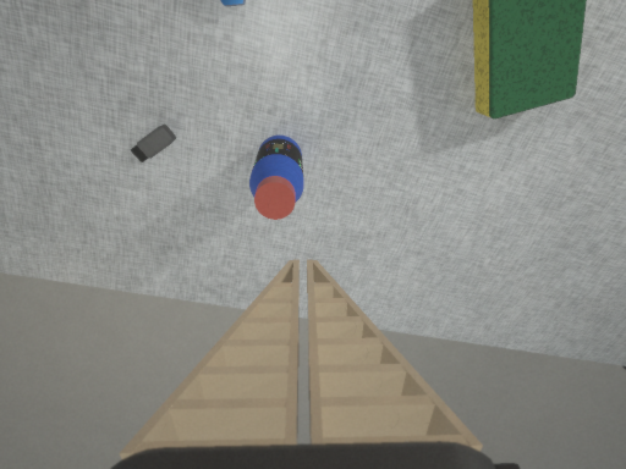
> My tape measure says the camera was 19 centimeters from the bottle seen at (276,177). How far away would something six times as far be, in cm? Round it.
114
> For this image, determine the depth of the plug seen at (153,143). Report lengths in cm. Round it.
24
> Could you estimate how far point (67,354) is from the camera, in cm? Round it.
111
